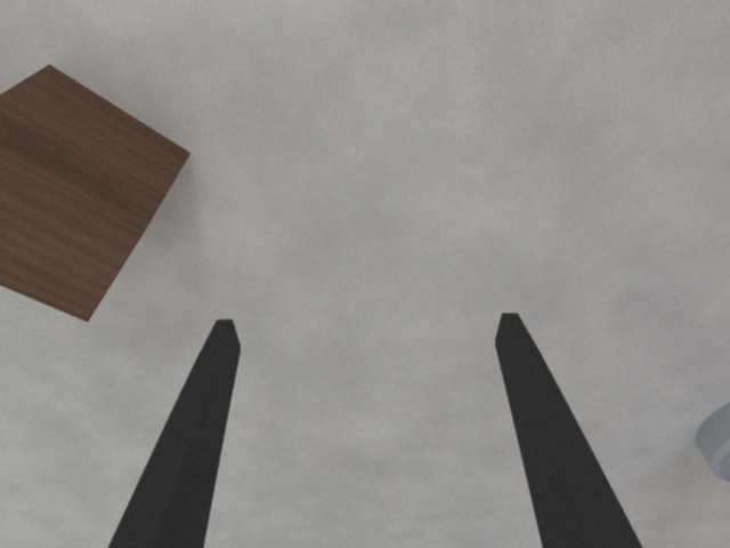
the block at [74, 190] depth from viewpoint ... 12.4 centimeters.
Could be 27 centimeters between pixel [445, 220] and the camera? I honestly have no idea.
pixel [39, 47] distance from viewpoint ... 14.6 centimeters.
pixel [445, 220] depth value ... 19 centimeters.
